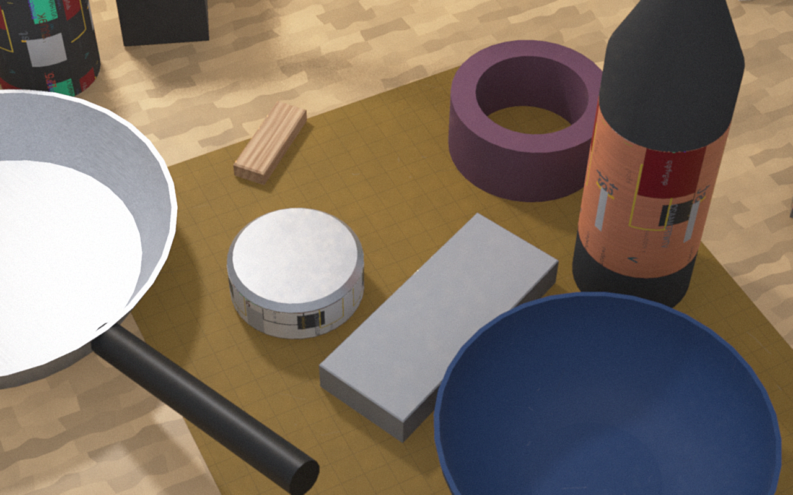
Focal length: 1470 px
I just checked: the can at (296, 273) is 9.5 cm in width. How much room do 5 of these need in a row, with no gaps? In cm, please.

Going by the figure you gave, it's 47.5 cm.

